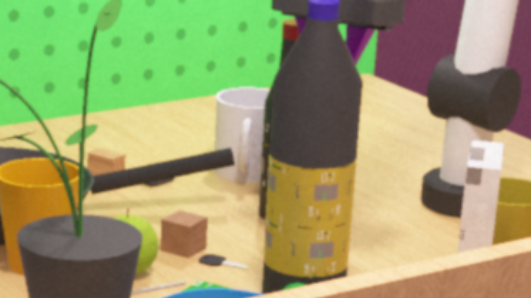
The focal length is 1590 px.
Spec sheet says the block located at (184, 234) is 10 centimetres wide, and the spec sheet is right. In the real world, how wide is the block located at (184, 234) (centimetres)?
10
